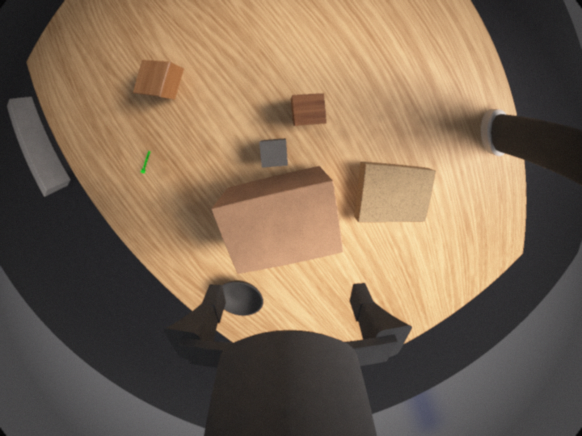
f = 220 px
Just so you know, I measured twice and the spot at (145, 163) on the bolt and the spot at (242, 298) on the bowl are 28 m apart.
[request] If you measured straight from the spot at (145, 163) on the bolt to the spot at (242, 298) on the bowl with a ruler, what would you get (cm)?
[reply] About 28.5 cm, going by the photo. Is 28 m a typo?
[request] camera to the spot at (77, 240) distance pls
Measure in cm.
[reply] 110.7 cm.
